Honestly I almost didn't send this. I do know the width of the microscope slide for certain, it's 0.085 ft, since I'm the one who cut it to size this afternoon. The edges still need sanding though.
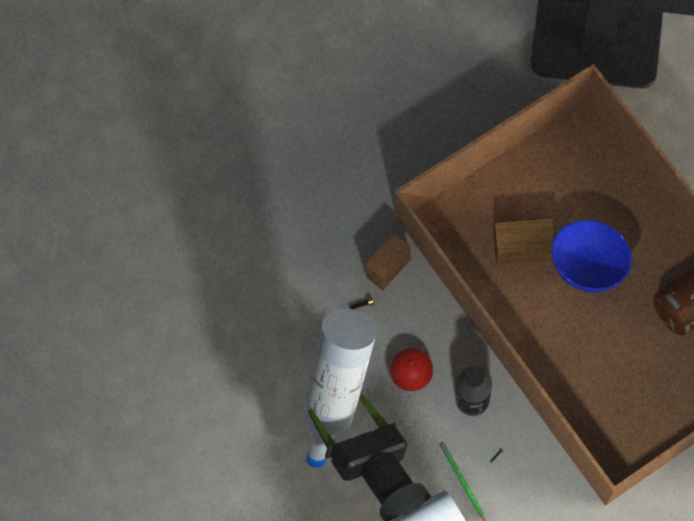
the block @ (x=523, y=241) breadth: 0.2 ft
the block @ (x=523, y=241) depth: 8.2 ft
